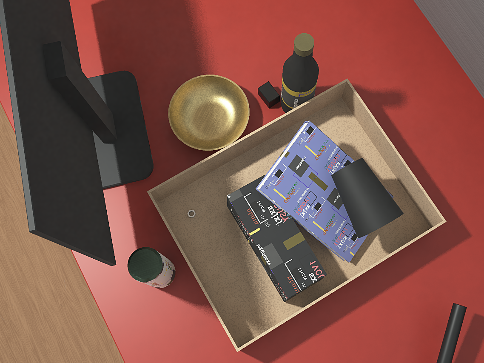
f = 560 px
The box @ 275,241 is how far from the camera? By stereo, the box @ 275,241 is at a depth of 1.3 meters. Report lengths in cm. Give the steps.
Depth = 130.0 cm (your figure)
There's nothing to calculate: the depth is 130.0 cm.
